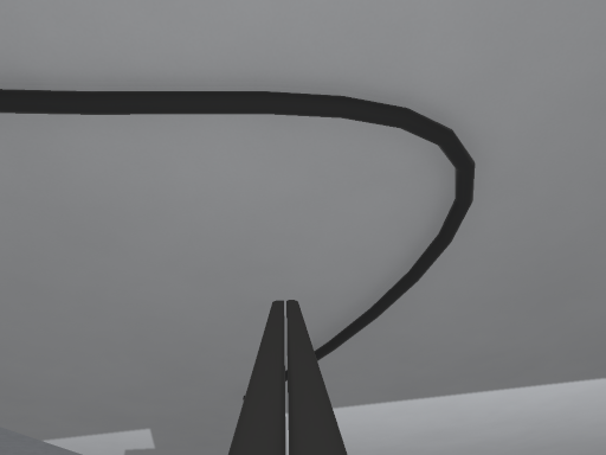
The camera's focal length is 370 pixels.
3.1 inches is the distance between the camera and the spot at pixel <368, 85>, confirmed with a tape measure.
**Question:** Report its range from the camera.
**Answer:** 3.1 inches

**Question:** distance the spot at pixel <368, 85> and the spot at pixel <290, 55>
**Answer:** 0.7 inches

